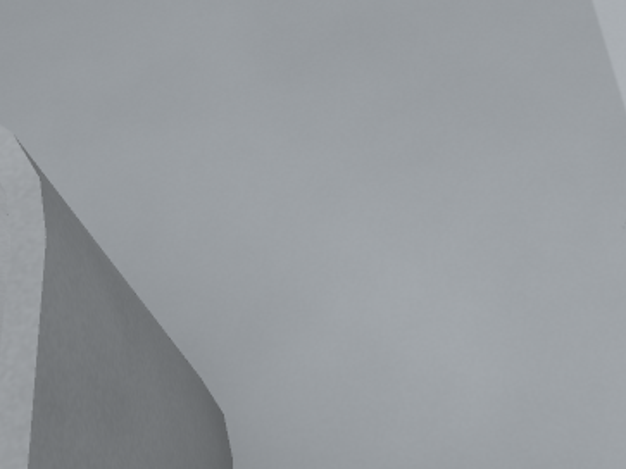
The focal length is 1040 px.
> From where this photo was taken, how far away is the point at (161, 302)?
19.6 cm
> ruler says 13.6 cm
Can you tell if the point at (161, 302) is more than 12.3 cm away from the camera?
yes
